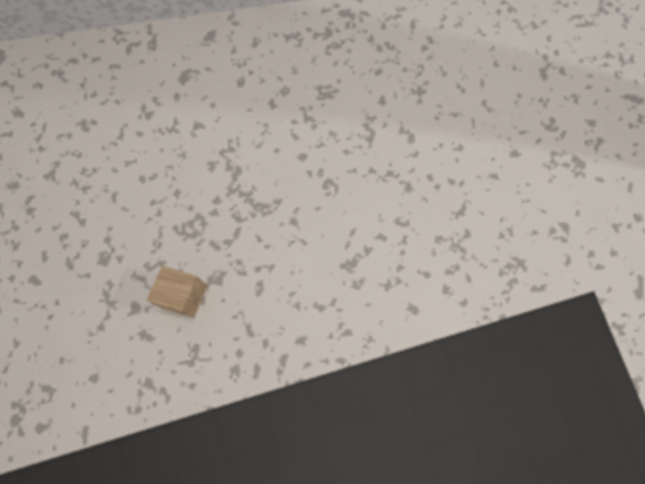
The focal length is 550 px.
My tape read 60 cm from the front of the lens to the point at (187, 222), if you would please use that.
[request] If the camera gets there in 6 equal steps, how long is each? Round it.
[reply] 10 cm
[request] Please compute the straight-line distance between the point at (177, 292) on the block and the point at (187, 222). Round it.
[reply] 9 cm
